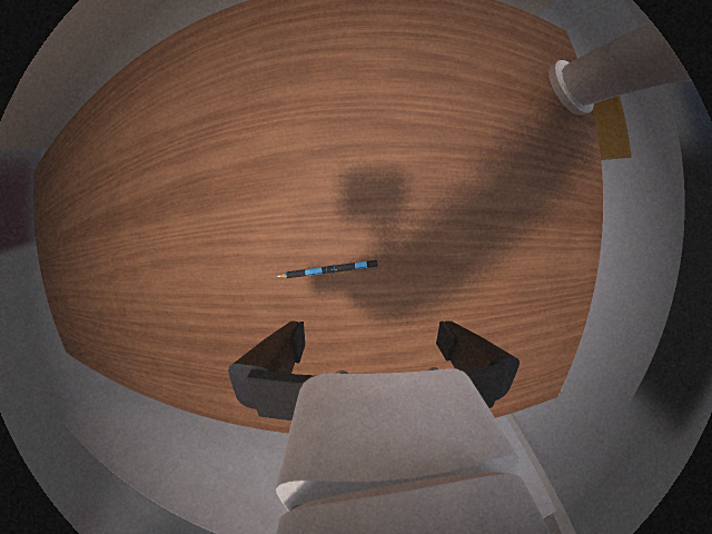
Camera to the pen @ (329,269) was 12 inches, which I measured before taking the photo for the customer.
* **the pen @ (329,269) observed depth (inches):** 12
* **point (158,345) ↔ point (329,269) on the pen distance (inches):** 17
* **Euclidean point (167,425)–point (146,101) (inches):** 40
